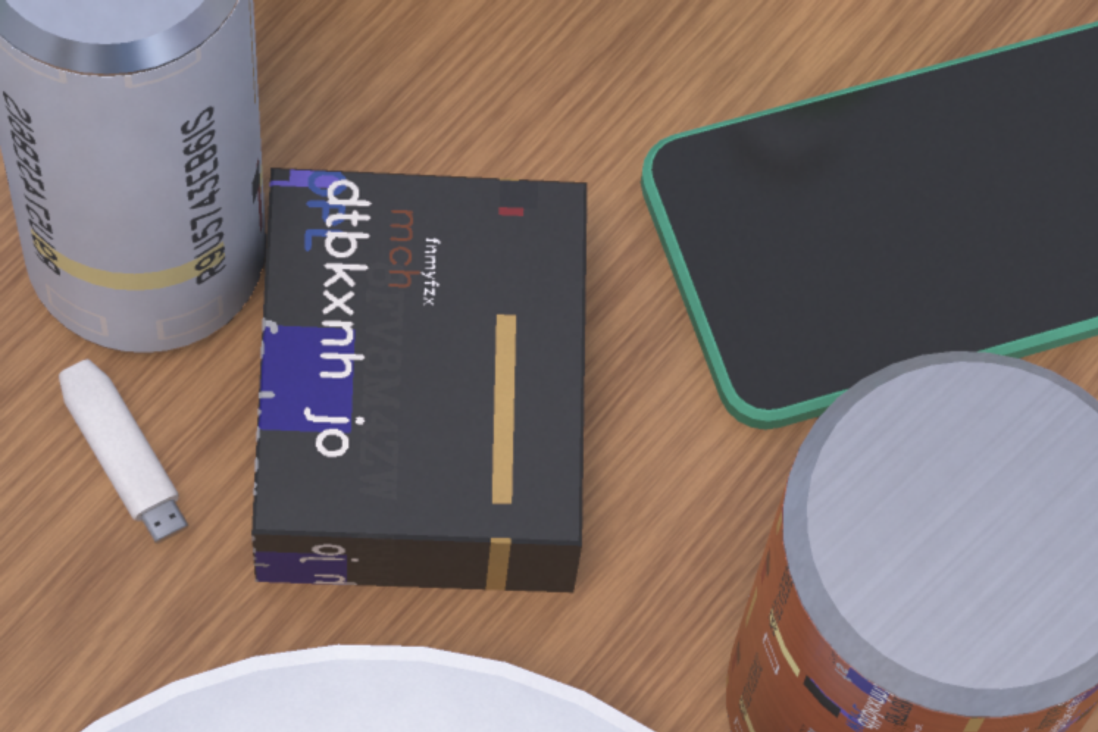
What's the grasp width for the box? About 69 mm.
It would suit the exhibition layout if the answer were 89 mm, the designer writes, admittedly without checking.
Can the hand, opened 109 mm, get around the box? yes
